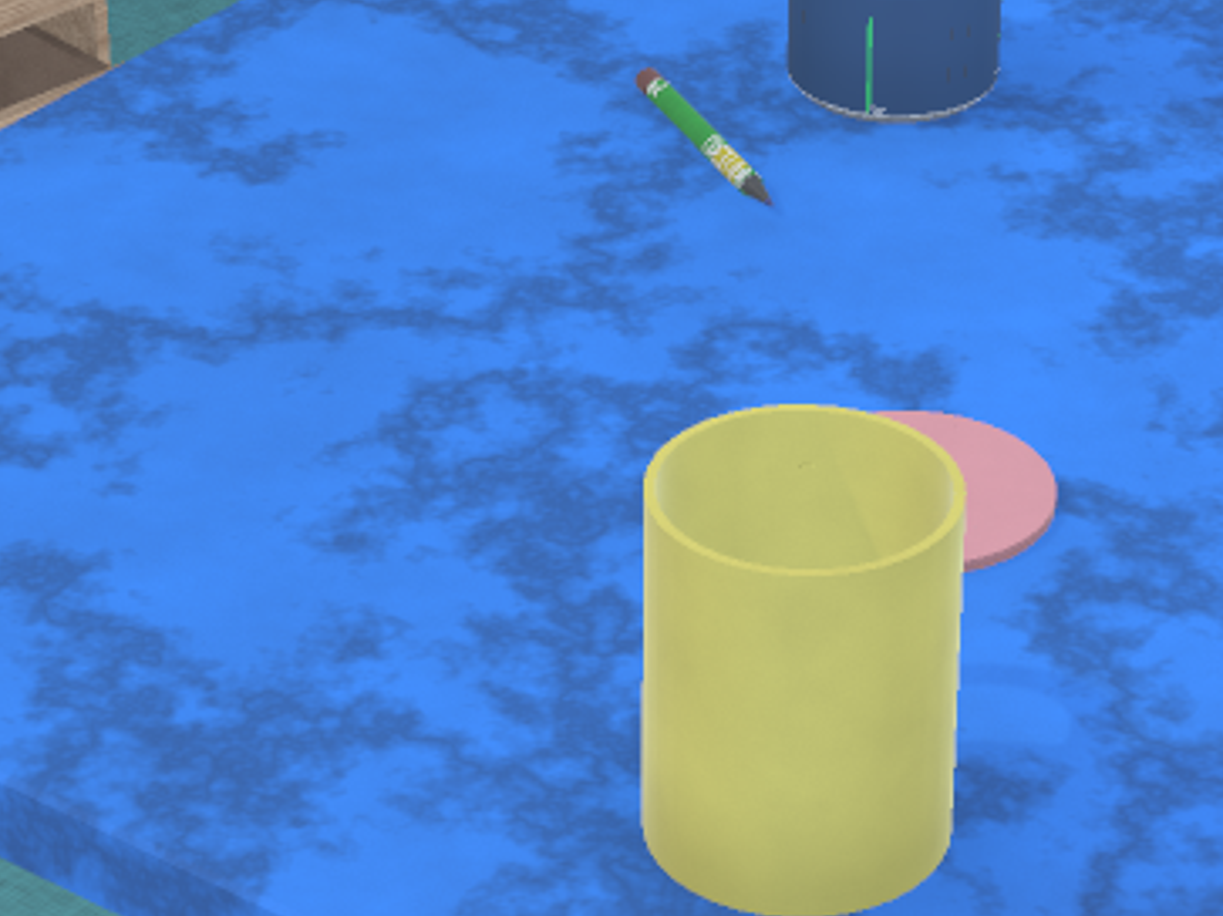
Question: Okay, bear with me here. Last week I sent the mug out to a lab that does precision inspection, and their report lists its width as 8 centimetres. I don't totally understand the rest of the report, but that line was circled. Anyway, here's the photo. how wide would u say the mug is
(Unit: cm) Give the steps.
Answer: Real span ≈ 8.0 cm (your figure)
Answer: 8.0 cm
